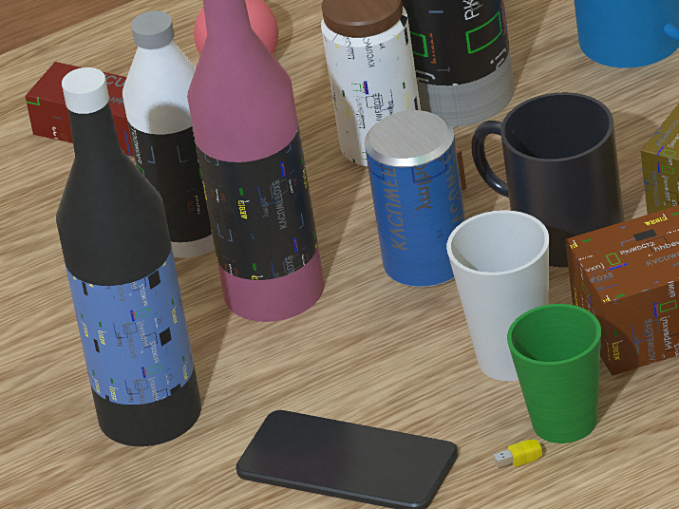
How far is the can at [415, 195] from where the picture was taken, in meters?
Roughly 3.39 meters.
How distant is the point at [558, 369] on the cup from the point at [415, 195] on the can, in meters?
approx 0.22 meters
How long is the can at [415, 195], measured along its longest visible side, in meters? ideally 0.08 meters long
Roughly 0.13 meters at its longest.
